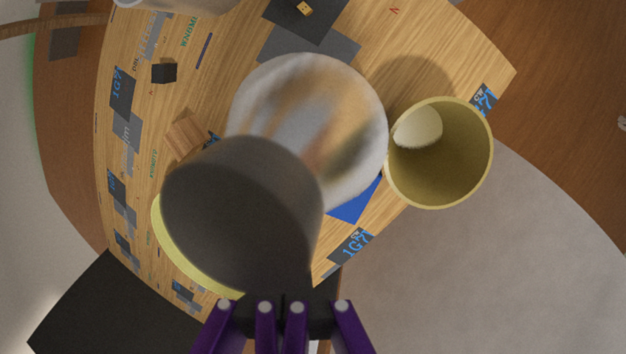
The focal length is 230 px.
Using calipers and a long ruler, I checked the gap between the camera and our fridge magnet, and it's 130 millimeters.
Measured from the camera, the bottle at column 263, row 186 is 29 millimeters away.
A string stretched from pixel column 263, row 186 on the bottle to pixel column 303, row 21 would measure 202 millimeters.
